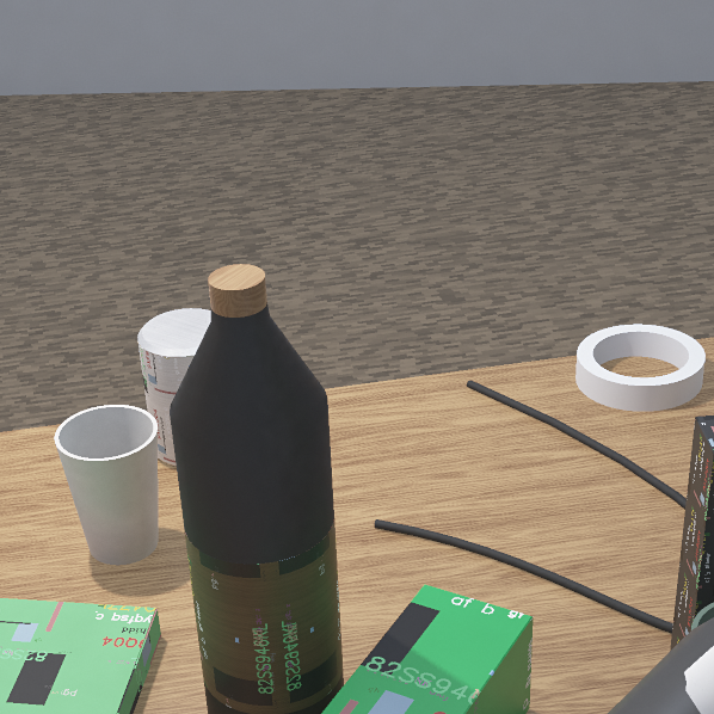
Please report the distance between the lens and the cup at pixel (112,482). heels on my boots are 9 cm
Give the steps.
Actual size ≈ 6.3 cm
Opposite edges: (68, 484), (157, 484)
Size in pixels = 157 - 68 = 89 px
Focal length ≈ 1510 px
Depth = focal length × actual size / size in pixels = 1510 × 6.3 / 89 = 106.9 cm
